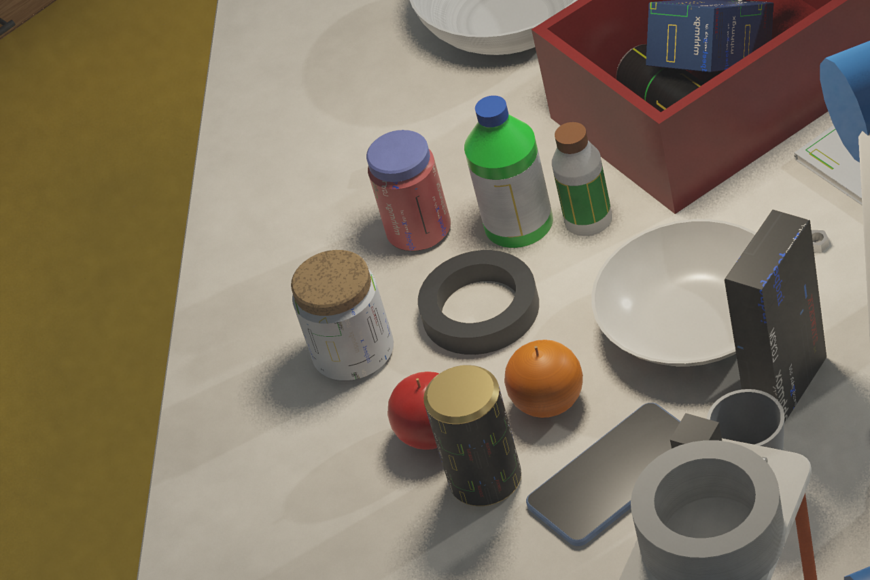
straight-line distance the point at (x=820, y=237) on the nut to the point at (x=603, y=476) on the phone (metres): 0.34
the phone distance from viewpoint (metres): 2.16
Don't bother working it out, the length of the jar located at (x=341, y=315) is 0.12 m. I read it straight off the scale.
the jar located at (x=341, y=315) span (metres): 0.12
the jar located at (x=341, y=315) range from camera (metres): 2.19
